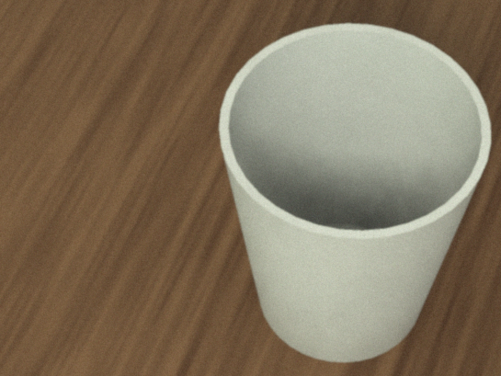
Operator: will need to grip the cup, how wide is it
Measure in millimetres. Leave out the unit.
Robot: 83
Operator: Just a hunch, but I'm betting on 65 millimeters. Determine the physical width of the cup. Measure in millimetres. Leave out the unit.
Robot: 83
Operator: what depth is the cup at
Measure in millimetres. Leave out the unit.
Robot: 574
